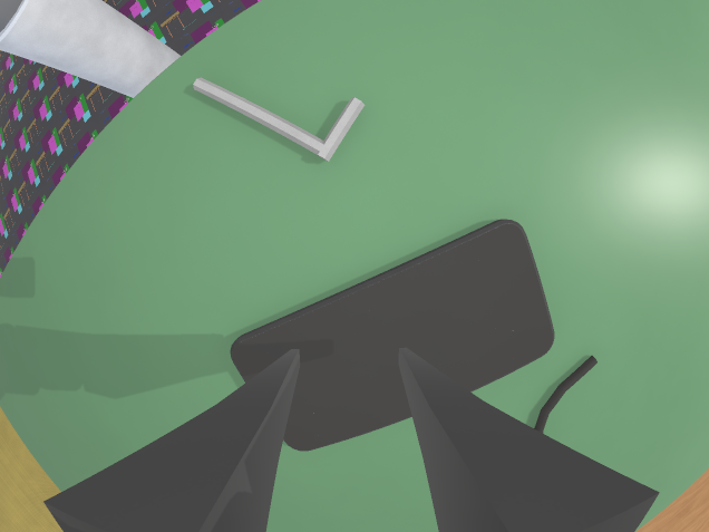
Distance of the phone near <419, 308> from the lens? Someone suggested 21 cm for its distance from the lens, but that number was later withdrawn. 15.2 cm or so.
